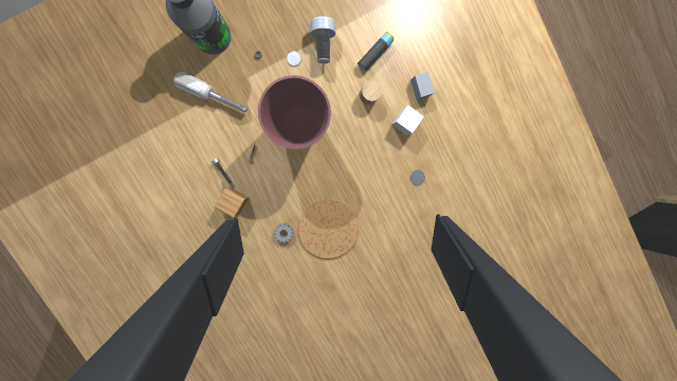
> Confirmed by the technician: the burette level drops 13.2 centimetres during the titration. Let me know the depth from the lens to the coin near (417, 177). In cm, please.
49.1
